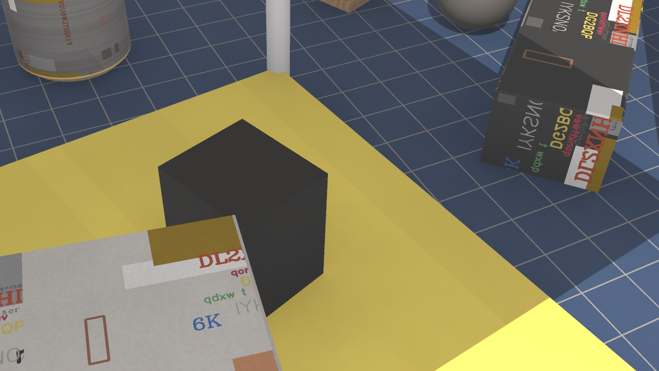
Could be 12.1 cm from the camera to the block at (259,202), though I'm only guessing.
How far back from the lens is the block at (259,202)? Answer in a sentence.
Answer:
The depth of the block at (259,202) is 22.8 cm.
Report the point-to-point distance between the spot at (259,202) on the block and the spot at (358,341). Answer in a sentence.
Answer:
The straight-line distance between the spot at (259,202) on the block and the spot at (358,341) is 5.6 cm.
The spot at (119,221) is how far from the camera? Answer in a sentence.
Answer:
The depth of the spot at (119,221) is 28.3 cm.
